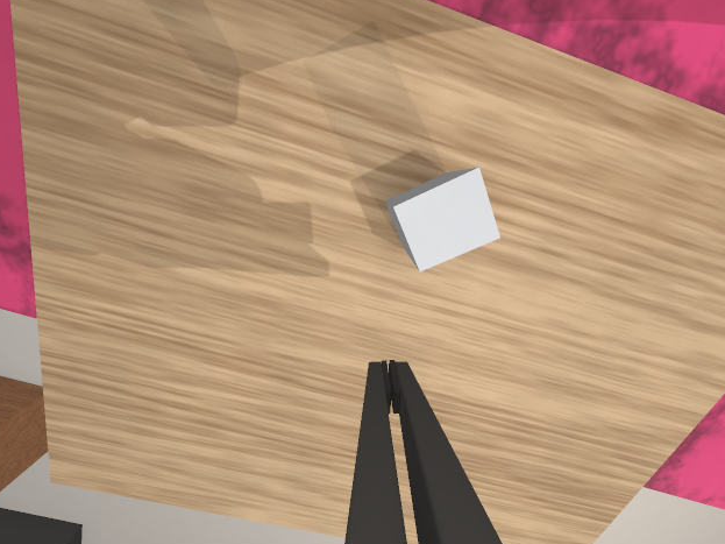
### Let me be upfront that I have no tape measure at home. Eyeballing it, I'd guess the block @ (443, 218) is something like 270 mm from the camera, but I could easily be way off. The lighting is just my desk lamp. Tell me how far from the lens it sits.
roughly 114 mm

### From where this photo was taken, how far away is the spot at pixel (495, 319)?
roughly 178 mm

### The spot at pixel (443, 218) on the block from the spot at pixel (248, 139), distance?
roughly 112 mm

